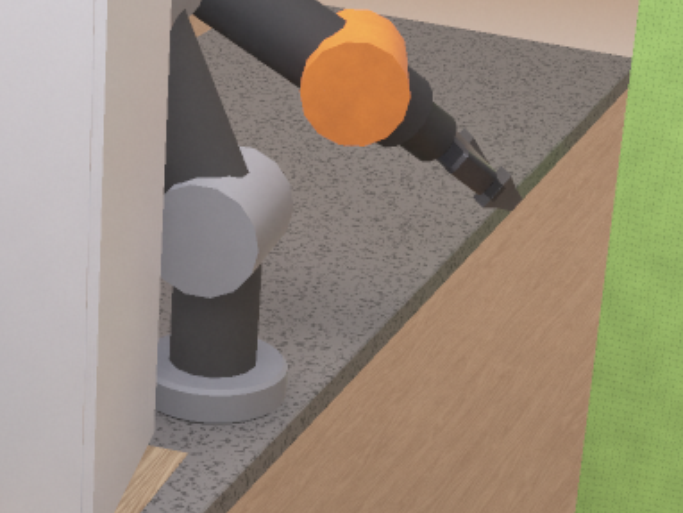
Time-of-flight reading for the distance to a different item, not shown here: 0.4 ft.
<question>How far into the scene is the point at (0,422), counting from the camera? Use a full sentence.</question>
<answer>Seen from the camera, the point at (0,422) lies at a depth of 5.7 ft.</answer>
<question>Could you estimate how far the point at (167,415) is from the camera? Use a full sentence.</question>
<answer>Relative to the camera, the point at (167,415) sits at a depth of 6.6 ft.</answer>
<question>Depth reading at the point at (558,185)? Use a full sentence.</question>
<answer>Seen from the camera, the point at (558,185) lies at a depth of 17.4 ft.</answer>
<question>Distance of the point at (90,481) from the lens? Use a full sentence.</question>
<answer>The point at (90,481) has a depth from the camera of 5.7 ft.</answer>
